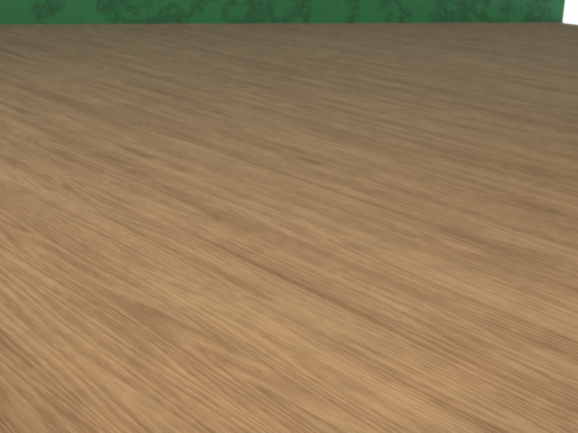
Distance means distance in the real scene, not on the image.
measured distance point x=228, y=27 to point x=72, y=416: 3513 mm
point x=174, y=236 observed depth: 1296 mm
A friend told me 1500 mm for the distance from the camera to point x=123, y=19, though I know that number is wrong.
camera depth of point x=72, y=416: 806 mm
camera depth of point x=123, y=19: 4112 mm
